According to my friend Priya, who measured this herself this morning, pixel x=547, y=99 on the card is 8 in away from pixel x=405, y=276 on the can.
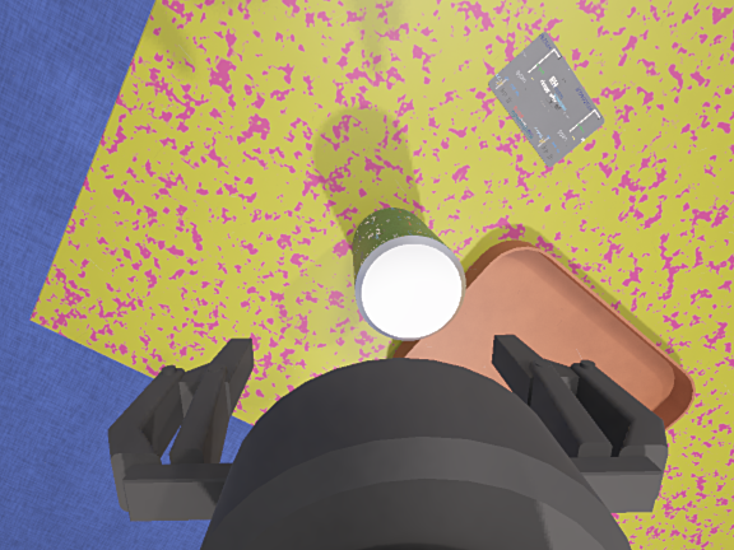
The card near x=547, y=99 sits 13 in from the camera.
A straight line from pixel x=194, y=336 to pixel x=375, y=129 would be 10 in long.
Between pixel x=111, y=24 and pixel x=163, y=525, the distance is 67 in.
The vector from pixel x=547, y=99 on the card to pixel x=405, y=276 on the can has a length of 8 in.
